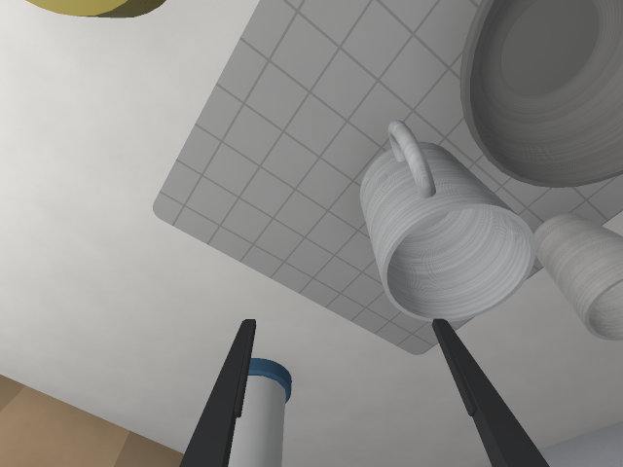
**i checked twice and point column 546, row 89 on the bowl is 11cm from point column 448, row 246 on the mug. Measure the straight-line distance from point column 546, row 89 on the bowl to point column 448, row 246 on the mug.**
11cm

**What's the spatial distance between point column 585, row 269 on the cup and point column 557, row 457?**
37cm

